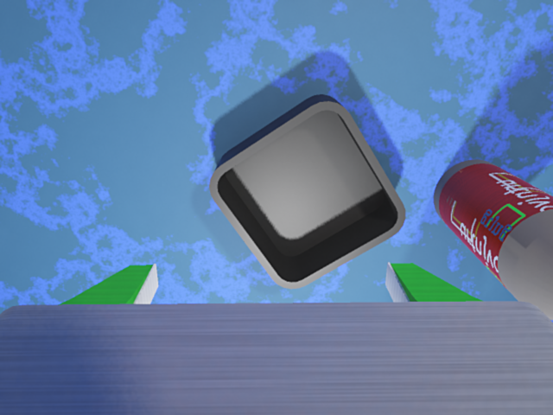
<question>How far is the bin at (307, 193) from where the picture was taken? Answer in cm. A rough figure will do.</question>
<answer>40 centimeters.</answer>
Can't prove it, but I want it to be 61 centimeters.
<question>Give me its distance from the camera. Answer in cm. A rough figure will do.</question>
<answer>40 centimeters.</answer>
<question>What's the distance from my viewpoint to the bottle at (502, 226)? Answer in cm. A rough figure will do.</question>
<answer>29 centimeters.</answer>
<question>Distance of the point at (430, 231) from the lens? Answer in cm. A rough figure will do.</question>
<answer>41 centimeters.</answer>
